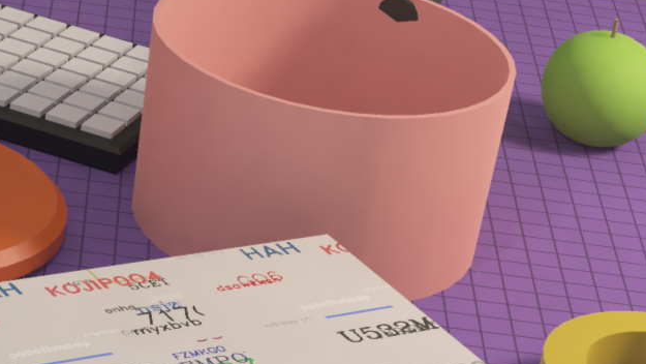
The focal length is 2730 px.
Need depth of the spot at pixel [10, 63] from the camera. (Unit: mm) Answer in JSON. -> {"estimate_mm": 1378}
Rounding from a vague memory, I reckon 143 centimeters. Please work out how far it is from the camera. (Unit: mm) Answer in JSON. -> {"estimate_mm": 1378}
